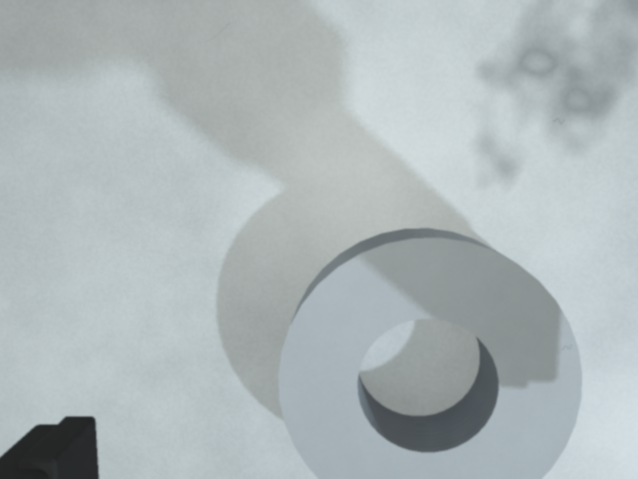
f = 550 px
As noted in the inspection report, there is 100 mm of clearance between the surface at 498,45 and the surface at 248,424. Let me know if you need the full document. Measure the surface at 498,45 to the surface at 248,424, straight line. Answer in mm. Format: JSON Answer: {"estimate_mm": 100}
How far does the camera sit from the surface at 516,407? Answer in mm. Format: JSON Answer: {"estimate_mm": 108}
